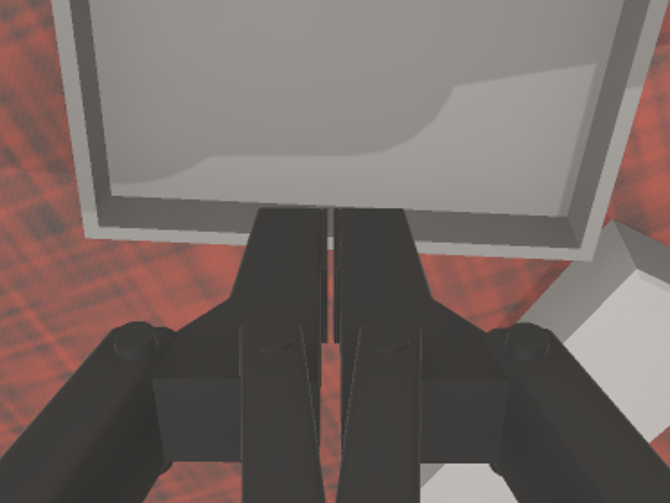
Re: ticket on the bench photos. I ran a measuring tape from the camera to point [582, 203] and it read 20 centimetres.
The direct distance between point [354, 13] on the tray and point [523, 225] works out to 7 centimetres.
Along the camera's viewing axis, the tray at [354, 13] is 18 centimetres out.
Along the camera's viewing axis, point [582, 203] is 20 centimetres out.
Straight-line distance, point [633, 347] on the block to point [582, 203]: 4 centimetres.
